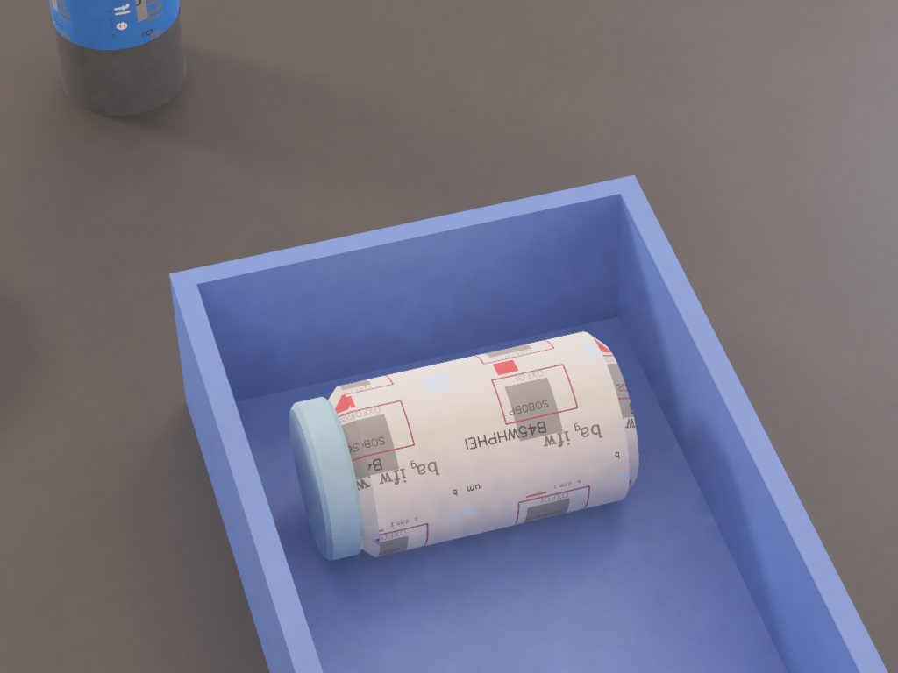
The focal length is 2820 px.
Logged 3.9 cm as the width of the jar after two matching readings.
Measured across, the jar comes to 3.9 cm.
